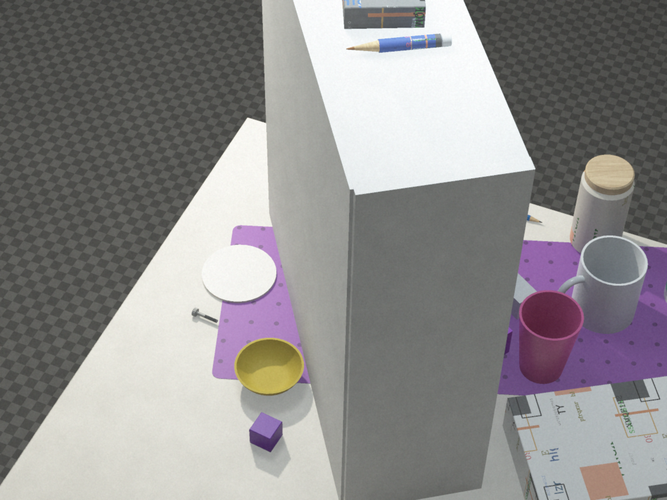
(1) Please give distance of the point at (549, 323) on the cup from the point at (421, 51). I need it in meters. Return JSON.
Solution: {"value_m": 0.54}
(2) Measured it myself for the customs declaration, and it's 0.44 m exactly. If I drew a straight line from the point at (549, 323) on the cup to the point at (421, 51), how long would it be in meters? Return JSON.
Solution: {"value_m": 0.44}
